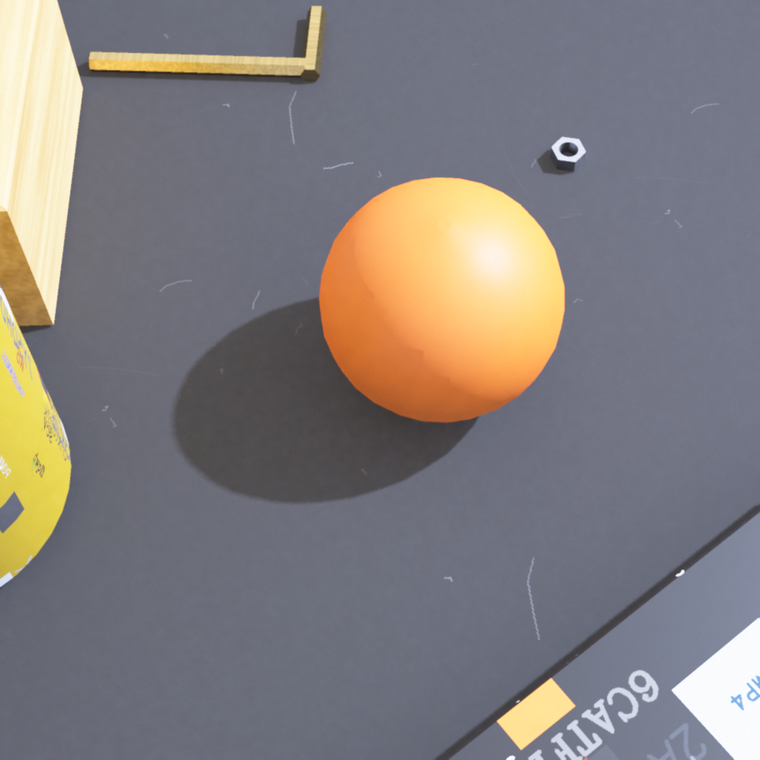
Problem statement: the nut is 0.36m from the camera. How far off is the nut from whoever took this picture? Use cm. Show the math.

Depth ≈ 36.0 cm (given)
No estimate is needed, so the answer is 36.0 cm.
